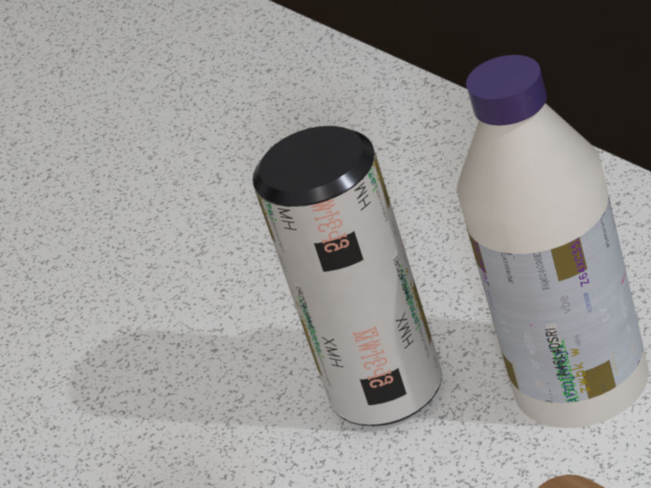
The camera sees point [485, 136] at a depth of 877 millimeters.
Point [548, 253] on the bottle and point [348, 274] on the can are 88 millimeters apart.
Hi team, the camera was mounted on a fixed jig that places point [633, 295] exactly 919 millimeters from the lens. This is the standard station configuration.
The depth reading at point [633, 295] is 919 millimeters.
